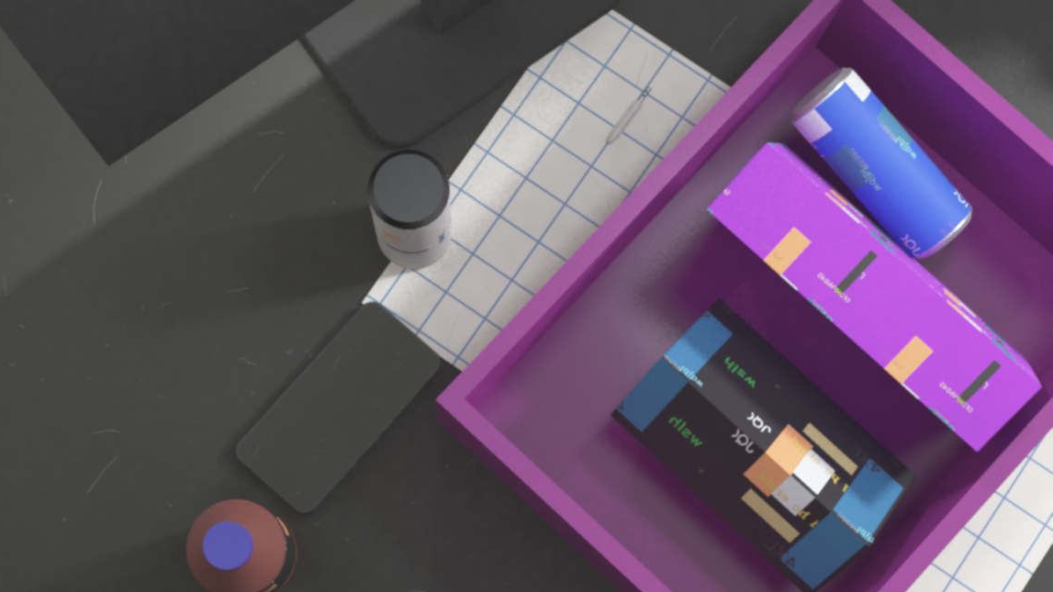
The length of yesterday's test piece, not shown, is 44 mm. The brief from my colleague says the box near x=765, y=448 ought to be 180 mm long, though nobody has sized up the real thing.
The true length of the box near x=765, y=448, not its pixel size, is 178 mm.
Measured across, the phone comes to 71 mm.
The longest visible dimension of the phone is 149 mm.
